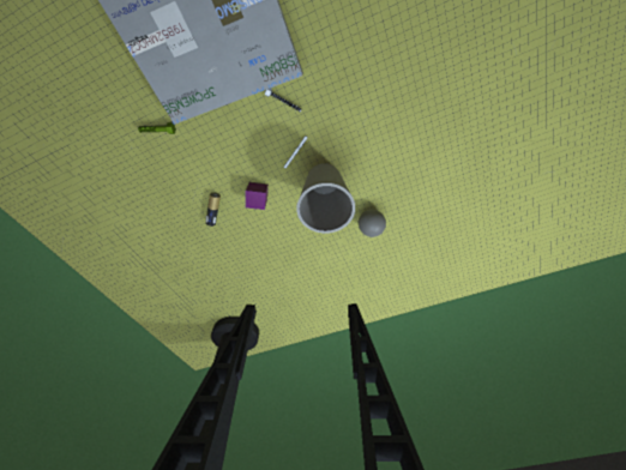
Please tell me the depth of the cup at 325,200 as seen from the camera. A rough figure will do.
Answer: 0.39 meters.
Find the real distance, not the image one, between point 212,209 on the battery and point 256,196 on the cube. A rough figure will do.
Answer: 0.07 meters.
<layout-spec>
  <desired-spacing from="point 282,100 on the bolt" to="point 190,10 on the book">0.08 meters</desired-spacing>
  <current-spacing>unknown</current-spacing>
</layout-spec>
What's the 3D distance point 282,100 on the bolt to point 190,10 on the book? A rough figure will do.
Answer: 0.12 meters.
